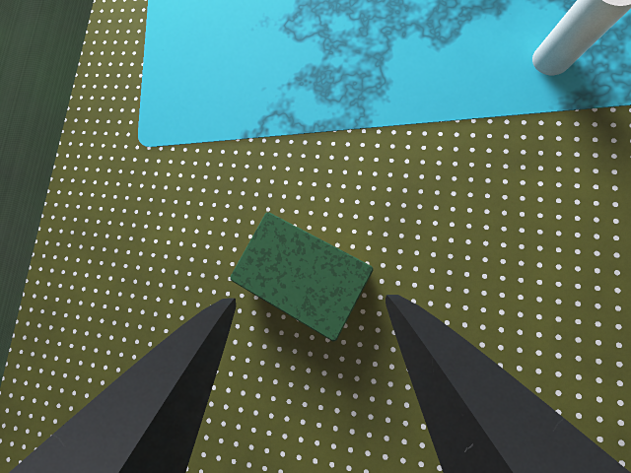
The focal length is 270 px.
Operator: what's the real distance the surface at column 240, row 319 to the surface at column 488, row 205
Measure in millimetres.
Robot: 220
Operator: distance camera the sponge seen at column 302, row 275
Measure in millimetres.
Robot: 189
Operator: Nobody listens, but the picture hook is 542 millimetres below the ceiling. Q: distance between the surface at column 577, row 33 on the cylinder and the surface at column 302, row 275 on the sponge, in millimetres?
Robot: 250
